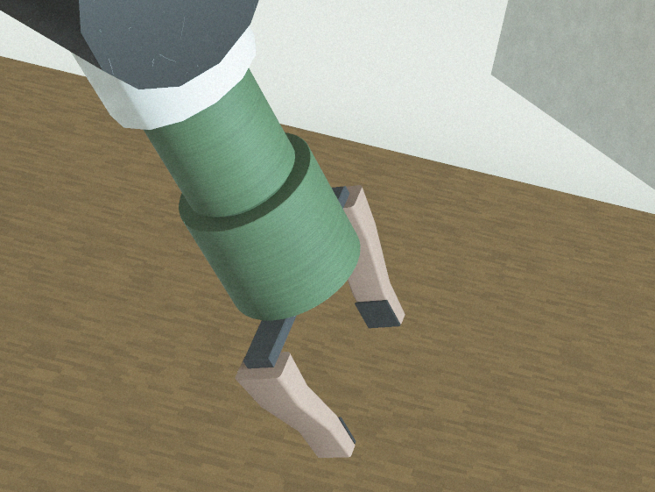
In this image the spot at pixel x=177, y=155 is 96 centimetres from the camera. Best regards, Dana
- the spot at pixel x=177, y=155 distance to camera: 96 centimetres.
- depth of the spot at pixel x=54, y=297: 506.2 centimetres.
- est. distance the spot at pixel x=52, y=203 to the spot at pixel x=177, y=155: 483 centimetres.
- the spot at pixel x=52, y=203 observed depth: 572.2 centimetres.
